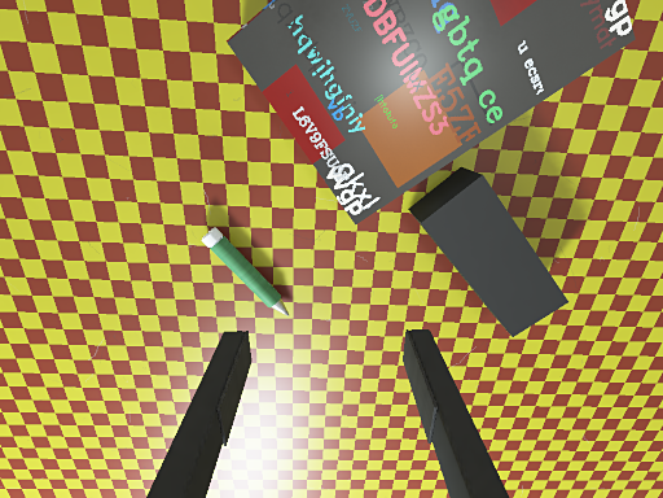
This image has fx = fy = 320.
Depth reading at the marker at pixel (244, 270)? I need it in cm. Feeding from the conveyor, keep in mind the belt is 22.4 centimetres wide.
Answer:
~23 cm
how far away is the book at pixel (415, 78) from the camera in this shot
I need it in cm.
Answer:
~17 cm
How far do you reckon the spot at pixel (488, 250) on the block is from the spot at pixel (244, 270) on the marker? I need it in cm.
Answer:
~16.5 cm
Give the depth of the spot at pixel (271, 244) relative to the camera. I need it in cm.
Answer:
~23.6 cm
